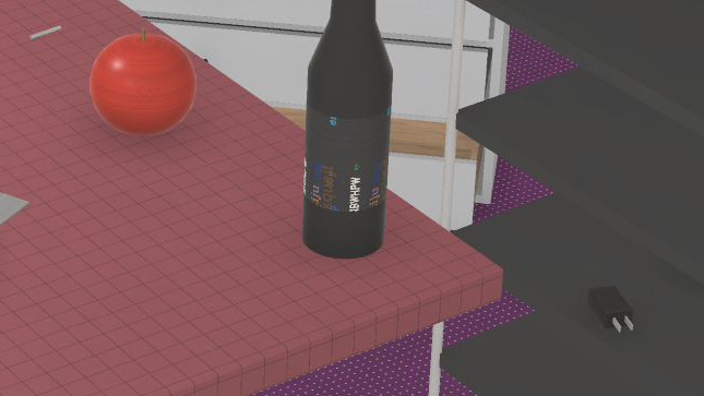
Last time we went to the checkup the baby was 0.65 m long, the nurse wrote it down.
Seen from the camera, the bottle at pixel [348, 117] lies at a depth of 1.87 m.
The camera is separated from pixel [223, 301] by 1.87 m.
